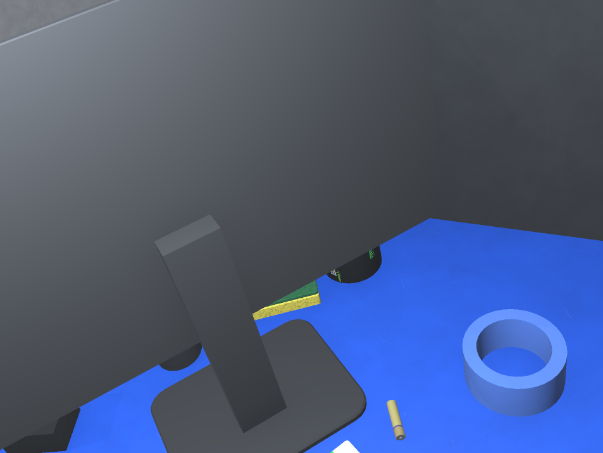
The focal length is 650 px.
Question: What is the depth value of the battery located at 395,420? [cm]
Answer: 70.1

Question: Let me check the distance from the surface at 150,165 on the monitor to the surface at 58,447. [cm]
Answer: 41.4

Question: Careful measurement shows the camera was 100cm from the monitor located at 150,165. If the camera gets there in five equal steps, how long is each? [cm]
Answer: 20

